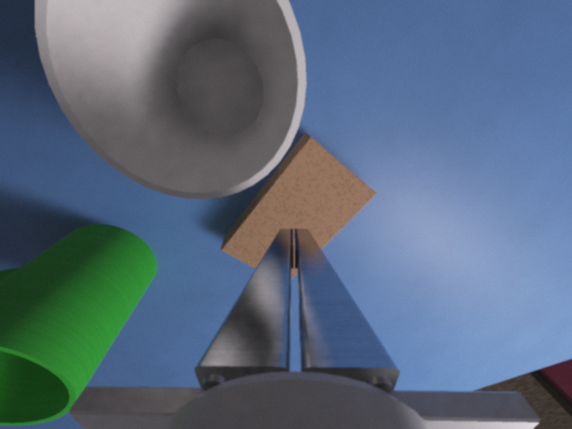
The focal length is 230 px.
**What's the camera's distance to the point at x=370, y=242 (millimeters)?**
approx. 218 mm

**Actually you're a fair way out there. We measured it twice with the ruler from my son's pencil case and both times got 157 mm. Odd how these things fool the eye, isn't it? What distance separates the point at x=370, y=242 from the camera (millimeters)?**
157 mm

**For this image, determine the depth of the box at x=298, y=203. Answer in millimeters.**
approx. 122 mm

